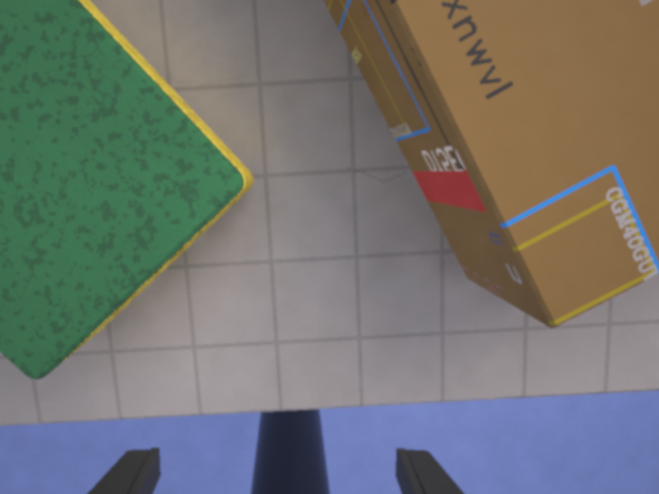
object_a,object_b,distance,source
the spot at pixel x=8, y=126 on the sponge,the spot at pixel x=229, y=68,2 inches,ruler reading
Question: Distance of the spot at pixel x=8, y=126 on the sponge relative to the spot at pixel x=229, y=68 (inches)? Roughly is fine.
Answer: 2 inches.

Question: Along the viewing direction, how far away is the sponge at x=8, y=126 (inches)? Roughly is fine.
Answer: 3 inches.

